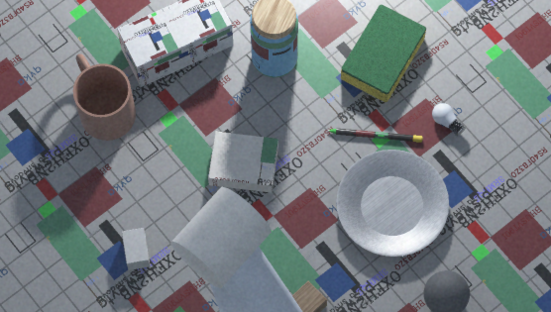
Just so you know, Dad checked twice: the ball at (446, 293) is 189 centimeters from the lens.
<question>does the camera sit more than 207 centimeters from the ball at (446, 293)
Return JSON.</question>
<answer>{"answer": false}</answer>
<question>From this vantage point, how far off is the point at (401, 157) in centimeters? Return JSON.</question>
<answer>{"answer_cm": 198}</answer>
